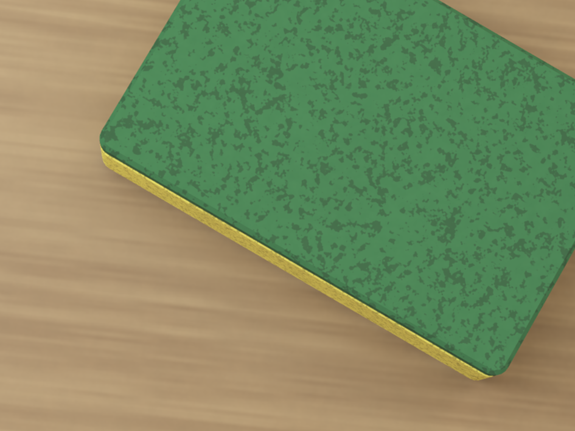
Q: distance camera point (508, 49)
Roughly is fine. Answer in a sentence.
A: It's about 18 inches away.
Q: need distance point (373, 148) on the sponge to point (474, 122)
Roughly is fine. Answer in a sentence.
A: It comes to 1 inch.
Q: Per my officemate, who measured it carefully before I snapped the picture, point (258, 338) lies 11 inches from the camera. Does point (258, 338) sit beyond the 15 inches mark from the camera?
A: No.
